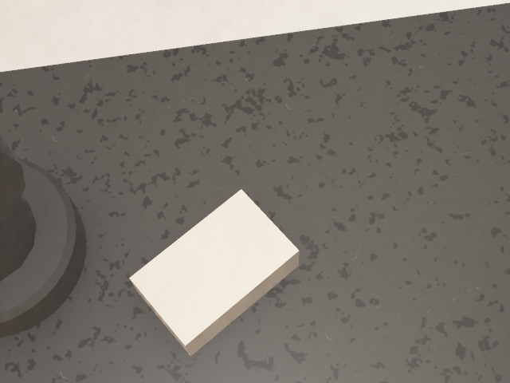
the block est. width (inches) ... 2.3
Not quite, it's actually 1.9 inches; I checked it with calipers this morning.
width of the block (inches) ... 1.9
